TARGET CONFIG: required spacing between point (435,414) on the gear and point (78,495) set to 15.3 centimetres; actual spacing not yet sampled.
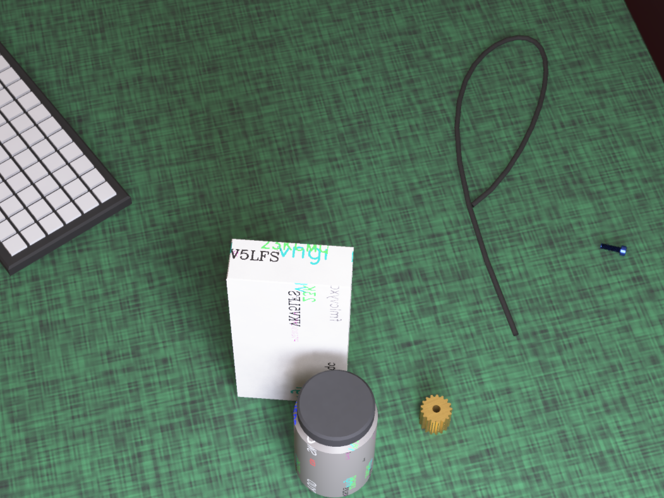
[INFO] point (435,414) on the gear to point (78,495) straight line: 30 centimetres.
